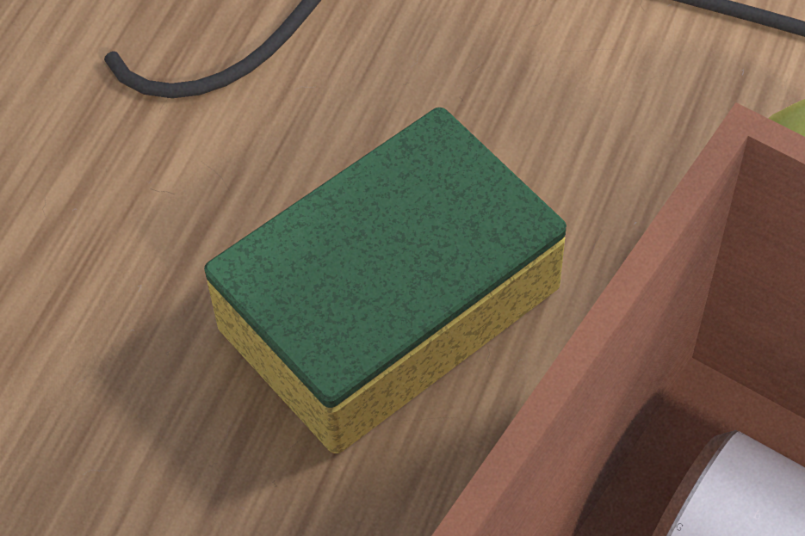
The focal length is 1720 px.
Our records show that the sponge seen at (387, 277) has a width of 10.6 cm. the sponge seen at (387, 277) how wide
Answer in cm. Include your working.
Physical size ≈ 10.6 cm (as stated)
Answer: 10.6 cm
